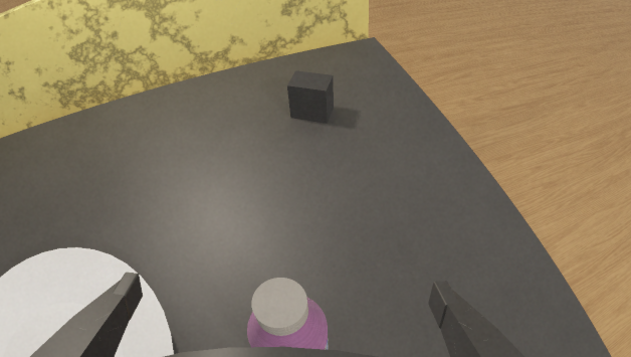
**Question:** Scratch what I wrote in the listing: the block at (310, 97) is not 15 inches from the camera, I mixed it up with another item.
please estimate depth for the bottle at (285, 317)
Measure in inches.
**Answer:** 7.9

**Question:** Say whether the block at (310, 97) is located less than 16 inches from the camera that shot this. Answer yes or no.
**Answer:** no

